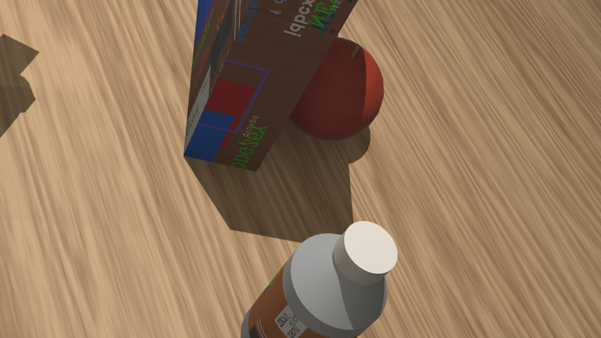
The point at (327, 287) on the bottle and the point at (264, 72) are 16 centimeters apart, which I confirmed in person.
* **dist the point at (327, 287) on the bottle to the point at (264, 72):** 16 centimeters
